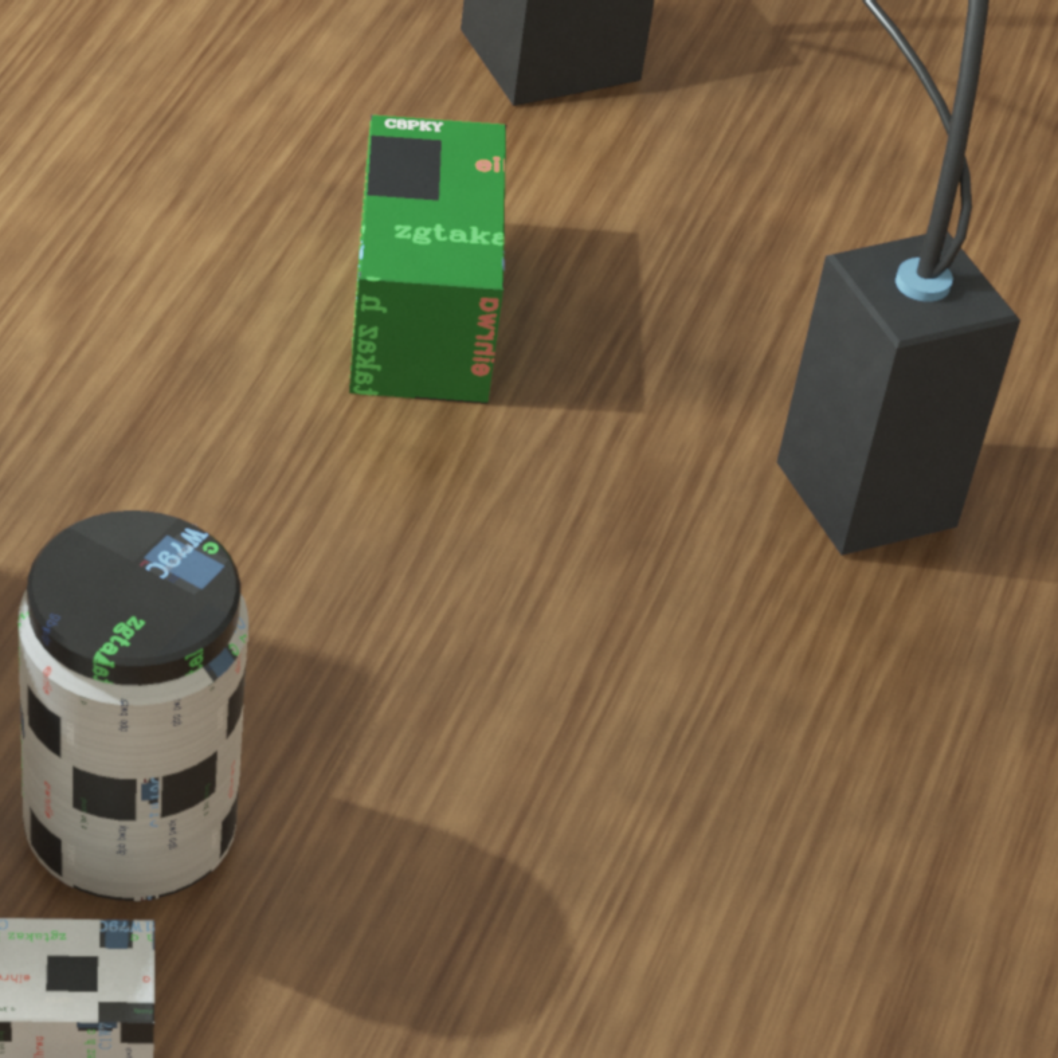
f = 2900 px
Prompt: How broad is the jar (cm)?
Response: 8.5 cm

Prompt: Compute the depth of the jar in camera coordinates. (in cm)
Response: 107.5 cm

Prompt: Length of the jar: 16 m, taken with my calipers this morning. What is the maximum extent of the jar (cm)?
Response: 16 m can't be right. It looks like about 16 cm.

